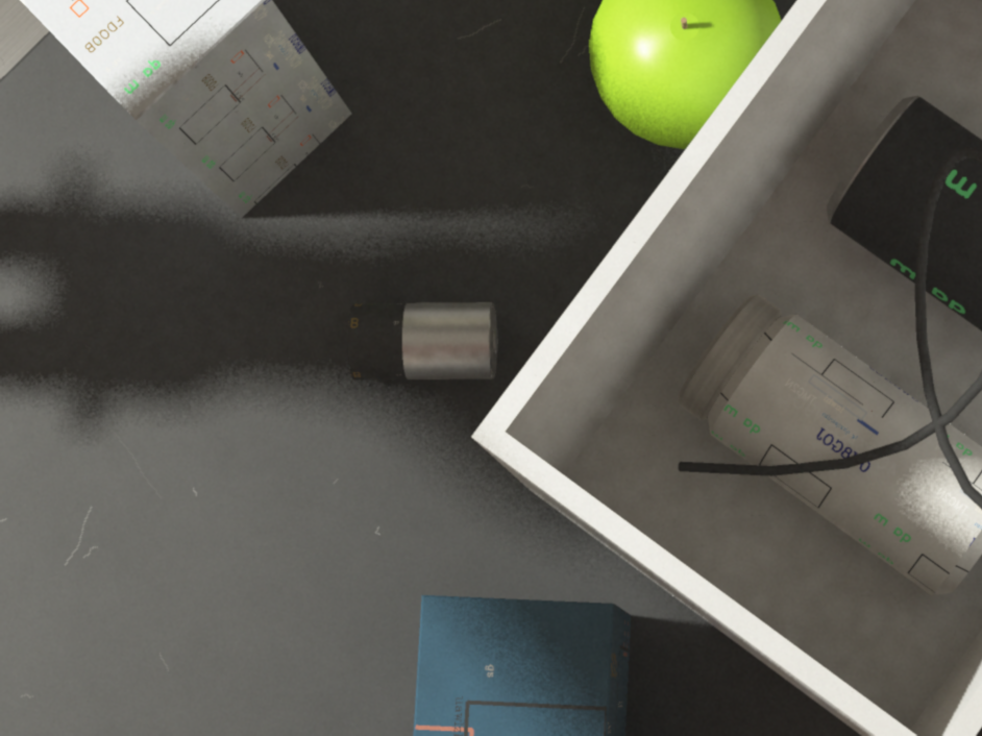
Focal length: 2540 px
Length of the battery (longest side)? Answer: It's about 6.4 centimeters long.
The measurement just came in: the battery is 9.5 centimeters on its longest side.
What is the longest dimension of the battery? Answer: It's 9.5 centimeters long.
